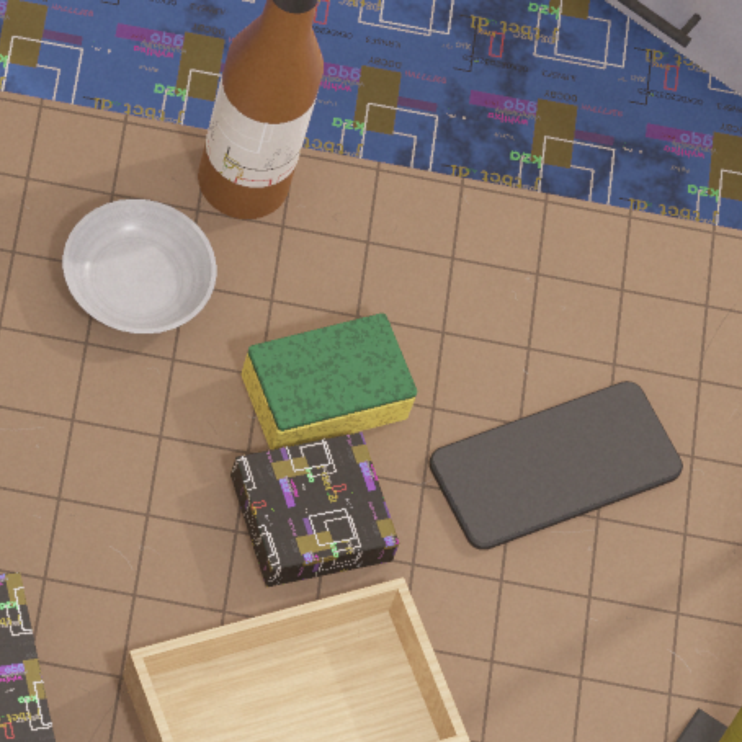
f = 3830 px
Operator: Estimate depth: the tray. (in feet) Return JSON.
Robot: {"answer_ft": 7.6}
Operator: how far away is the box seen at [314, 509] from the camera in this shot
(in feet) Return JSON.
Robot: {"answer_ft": 7.7}
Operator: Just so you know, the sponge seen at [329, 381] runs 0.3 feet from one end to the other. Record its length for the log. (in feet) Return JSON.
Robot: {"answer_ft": 0.3}
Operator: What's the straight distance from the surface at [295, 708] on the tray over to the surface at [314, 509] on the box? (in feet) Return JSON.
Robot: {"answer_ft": 0.4}
